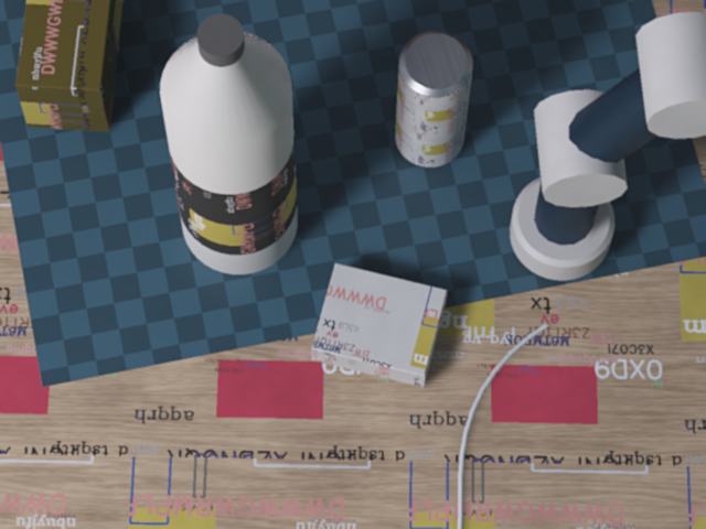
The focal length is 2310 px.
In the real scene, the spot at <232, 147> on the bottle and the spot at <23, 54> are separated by 0.27 metres, point to point.
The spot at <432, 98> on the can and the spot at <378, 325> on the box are 0.17 metres apart.
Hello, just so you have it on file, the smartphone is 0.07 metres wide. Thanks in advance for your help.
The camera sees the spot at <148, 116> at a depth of 1.79 metres.
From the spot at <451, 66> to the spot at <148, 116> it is 0.27 metres.
